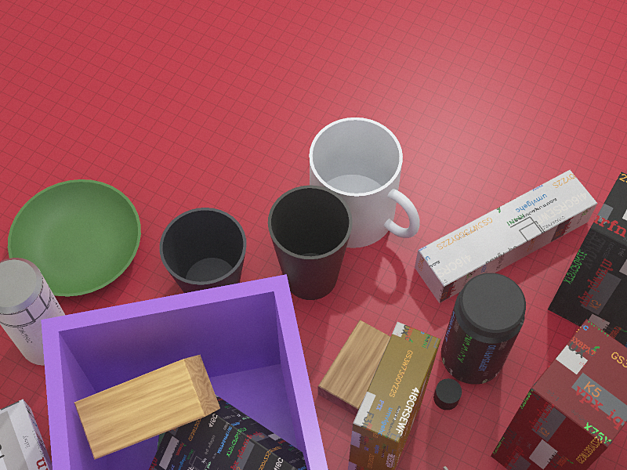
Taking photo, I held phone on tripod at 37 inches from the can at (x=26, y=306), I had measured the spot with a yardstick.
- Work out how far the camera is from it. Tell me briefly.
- Based on your figure, 37 inches.
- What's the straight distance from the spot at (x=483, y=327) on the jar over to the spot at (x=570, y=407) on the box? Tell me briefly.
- It comes to 5.3 inches.
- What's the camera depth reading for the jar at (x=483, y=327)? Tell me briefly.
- That's 36.6 inches.
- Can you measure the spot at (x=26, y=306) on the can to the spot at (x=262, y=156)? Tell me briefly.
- 14.8 inches
